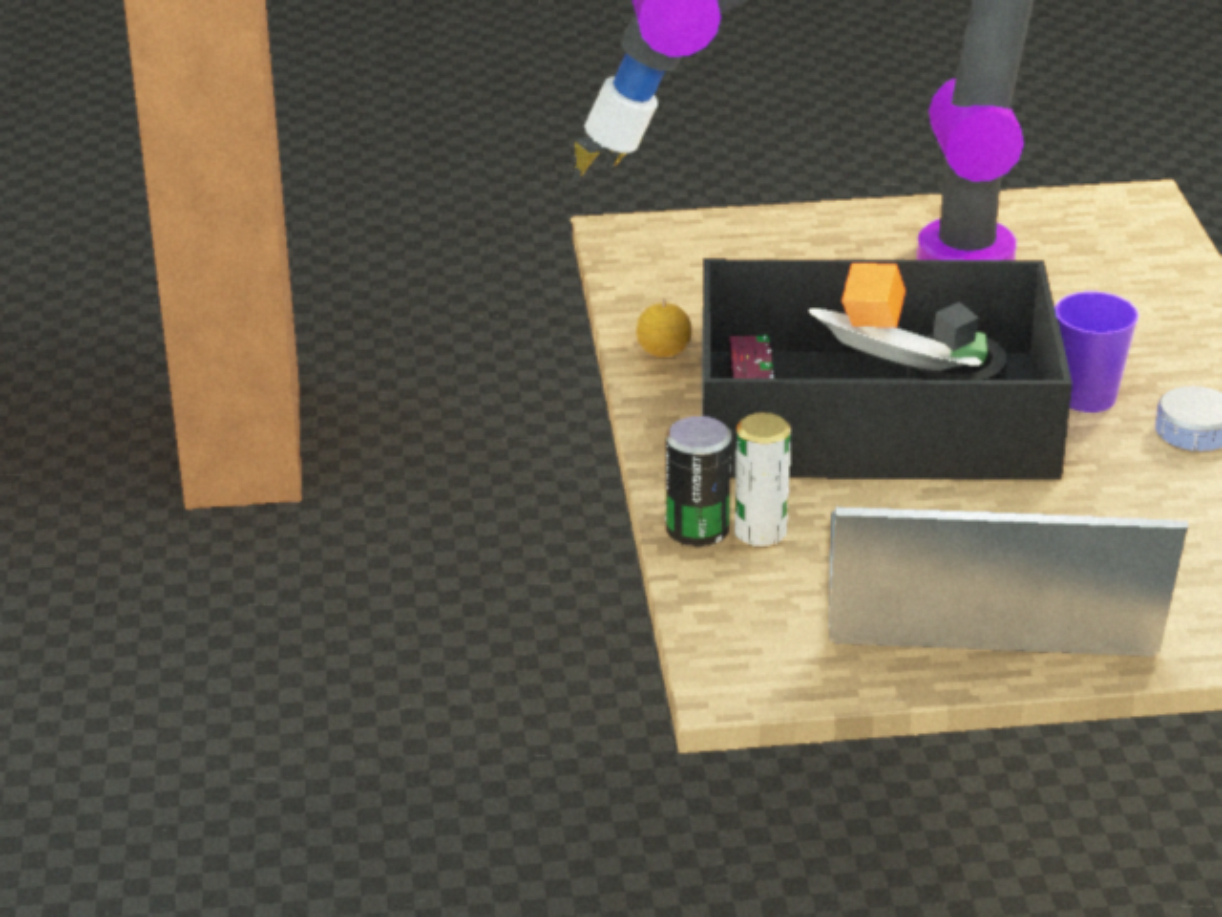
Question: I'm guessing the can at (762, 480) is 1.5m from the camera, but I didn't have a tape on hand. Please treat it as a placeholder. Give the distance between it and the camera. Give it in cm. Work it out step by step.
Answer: Real size ≈ 5.2 cm
Opposite edges: (735, 479), (787, 481)
Size in the image = √((787 − 735)² + (481 − 479)²) = 52 px
Focal length ≈ 2630 px
Depth = focal length × real size / size in the image = 2630 × 5.2 / 52 = 263.0 cm
